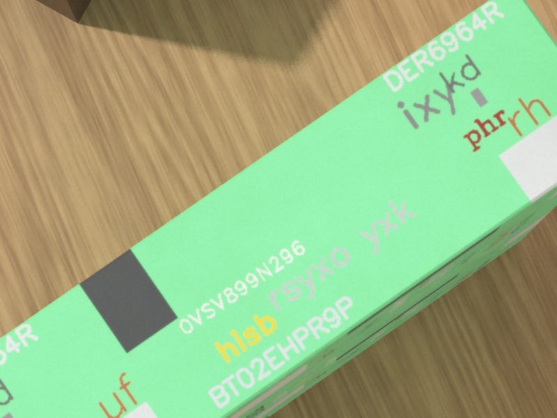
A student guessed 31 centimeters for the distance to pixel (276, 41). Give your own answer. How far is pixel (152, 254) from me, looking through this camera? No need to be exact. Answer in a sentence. Pixel (152, 254) has a depth from the camera of 62 centimeters.
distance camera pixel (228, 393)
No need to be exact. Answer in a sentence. Relative to the camera, pixel (228, 393) sits at a depth of 61 centimeters.
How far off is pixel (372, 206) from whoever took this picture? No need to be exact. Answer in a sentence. Measured from the camera, pixel (372, 206) is 62 centimeters away.
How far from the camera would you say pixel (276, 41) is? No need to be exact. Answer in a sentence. Pixel (276, 41) sits 91 centimeters from the camera.
